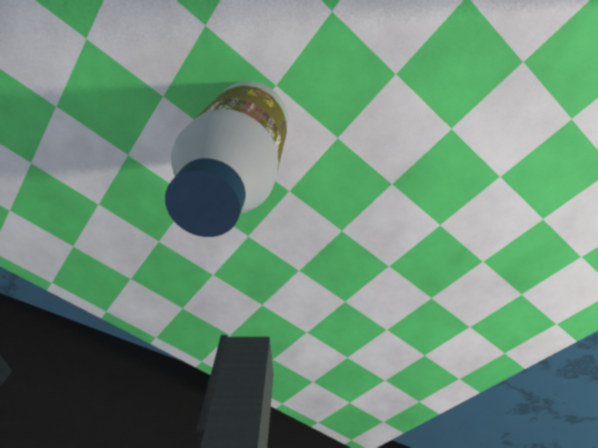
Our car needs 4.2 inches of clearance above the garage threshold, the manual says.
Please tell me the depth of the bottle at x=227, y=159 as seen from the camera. 6 inches
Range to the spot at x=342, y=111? 9.6 inches
